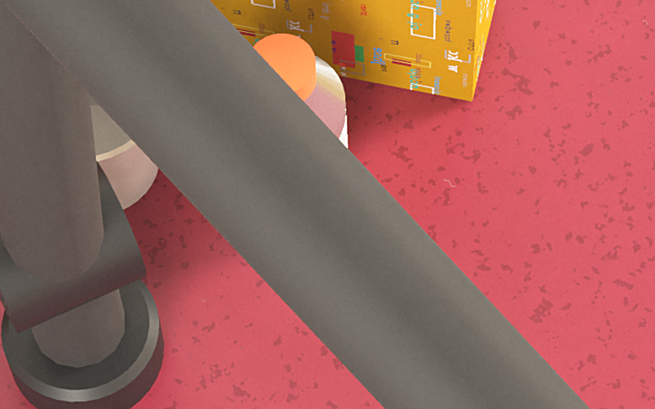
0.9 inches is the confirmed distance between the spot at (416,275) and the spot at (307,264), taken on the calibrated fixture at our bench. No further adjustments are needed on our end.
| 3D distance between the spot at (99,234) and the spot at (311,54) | 4.3 inches |
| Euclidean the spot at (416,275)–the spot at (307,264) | 0.9 inches |
